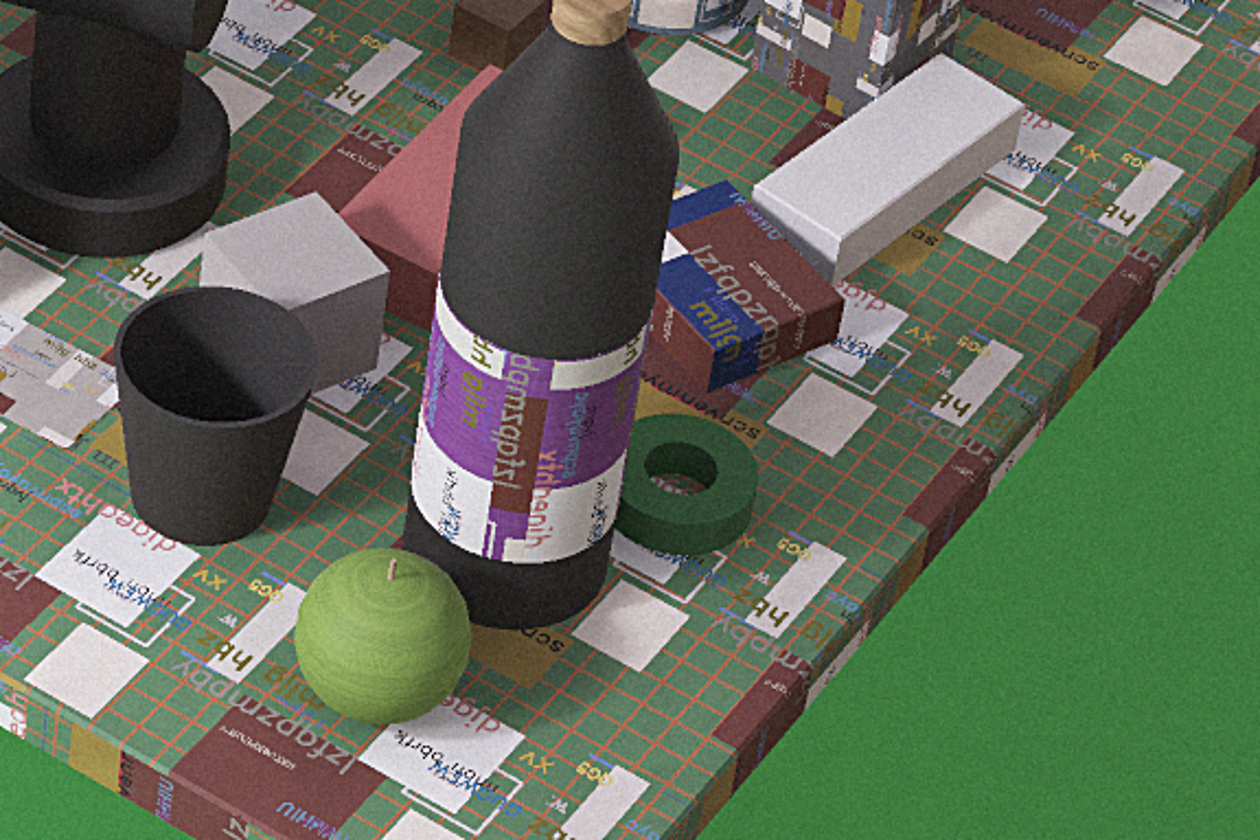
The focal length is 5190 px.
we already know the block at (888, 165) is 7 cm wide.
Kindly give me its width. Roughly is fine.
7 cm

